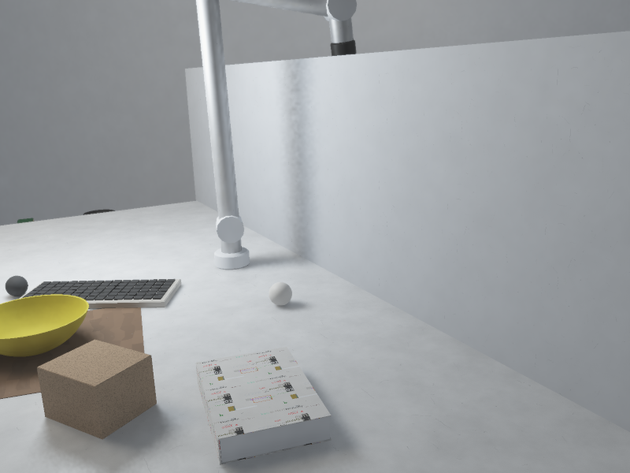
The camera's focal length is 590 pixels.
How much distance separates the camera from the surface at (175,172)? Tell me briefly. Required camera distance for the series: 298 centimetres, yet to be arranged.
I'd say 374 centimetres.

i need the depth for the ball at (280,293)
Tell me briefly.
It's about 110.7 centimetres away.

